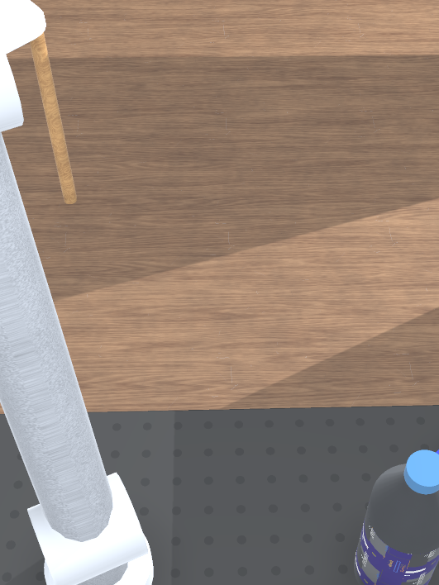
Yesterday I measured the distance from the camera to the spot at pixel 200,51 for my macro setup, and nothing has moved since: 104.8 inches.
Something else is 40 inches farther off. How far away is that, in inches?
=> 144.8
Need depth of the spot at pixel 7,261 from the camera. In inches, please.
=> 25.7
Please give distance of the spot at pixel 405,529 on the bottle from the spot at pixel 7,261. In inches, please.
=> 16.4
